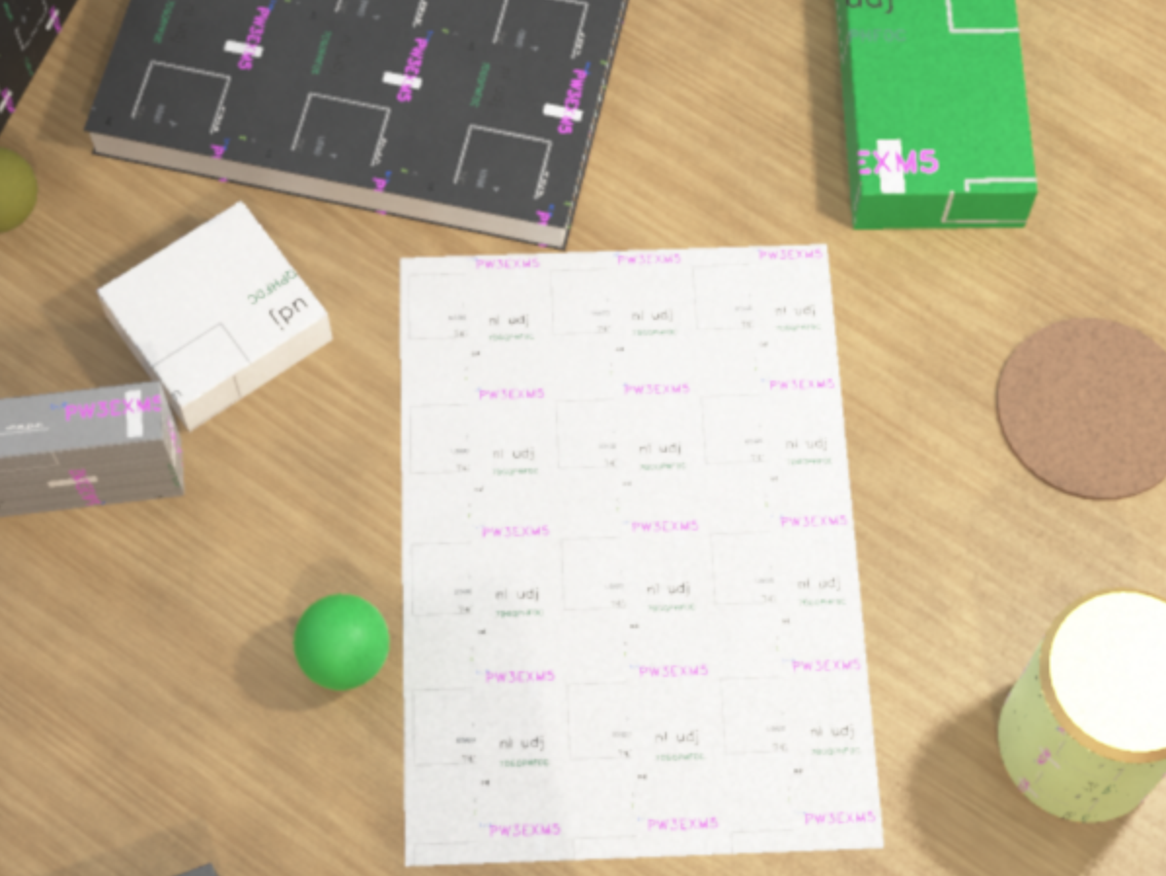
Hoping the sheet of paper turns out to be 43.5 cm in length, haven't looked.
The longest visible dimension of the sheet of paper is 29.3 cm.
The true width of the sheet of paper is 20.9 cm.
